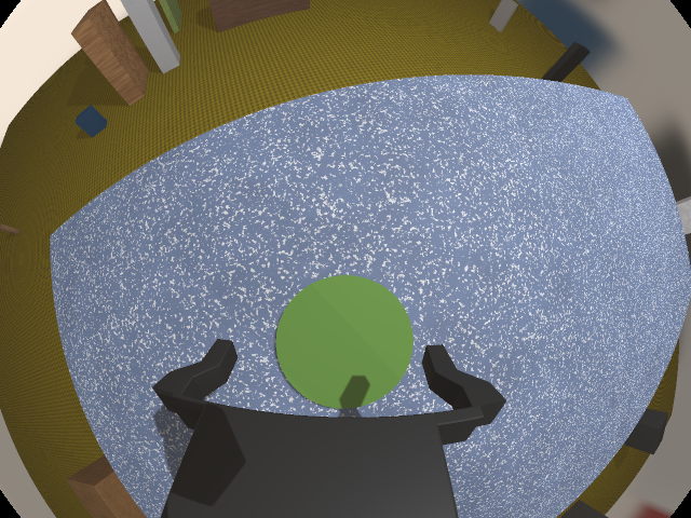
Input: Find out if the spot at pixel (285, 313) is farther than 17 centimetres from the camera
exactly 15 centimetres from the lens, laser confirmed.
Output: Nope.
